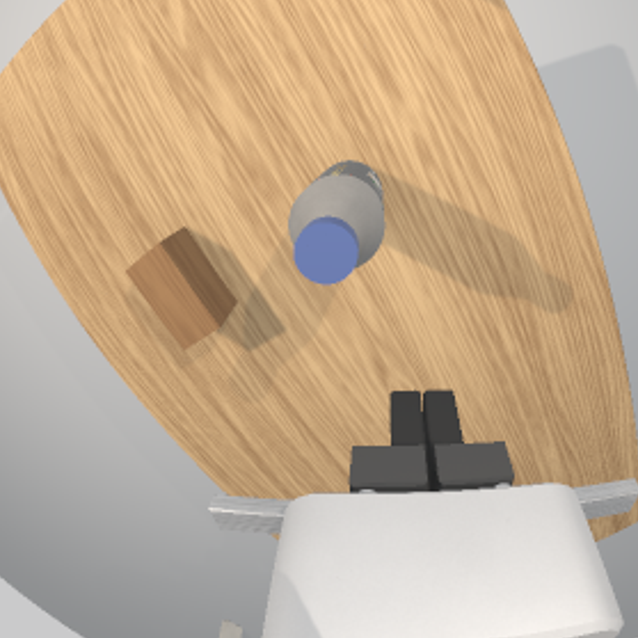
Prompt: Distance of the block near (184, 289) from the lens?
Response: 14 inches

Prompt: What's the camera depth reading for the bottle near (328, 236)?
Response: 7.5 inches

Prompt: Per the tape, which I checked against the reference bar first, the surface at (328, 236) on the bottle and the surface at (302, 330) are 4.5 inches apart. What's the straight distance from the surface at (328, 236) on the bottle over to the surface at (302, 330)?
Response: 4.5 inches

